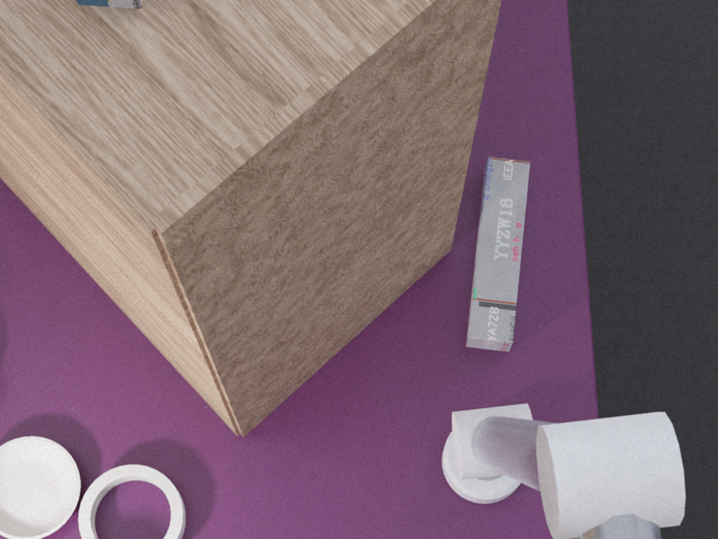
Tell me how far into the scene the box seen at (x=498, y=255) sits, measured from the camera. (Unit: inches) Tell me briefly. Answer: Roughly 55.3 in from the viewpoint.
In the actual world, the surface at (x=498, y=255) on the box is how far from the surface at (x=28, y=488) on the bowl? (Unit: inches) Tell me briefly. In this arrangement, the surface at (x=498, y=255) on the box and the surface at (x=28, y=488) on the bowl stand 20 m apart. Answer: About 20 in, going by the photo. Is 20 m a typo?
